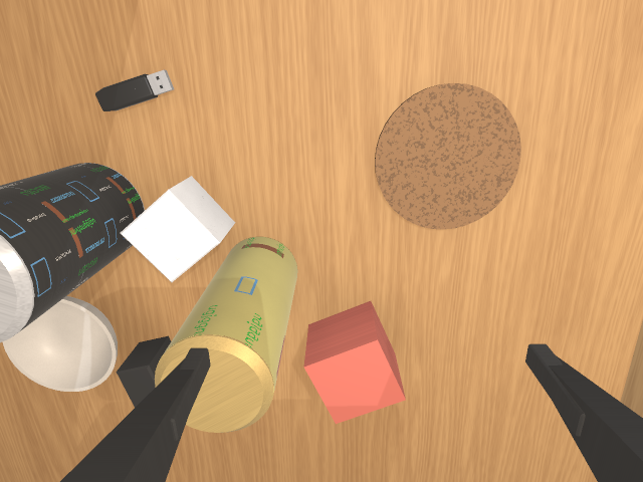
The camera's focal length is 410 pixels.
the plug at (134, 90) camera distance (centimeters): 25.7
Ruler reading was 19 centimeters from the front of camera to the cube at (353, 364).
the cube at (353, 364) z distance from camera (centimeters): 19
